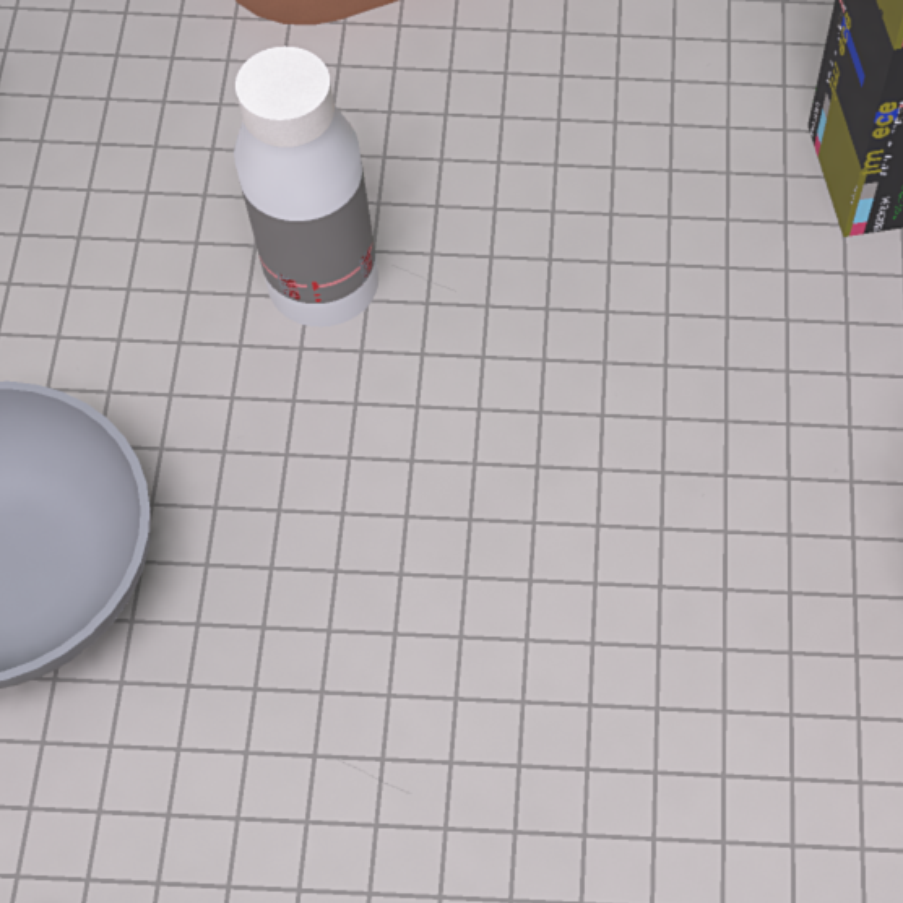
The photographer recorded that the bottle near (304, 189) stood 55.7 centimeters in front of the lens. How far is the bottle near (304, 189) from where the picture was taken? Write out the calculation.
Depth ≈ 55.7 cm, as given
There's nothing to calculate: the depth is 55.7 cm.
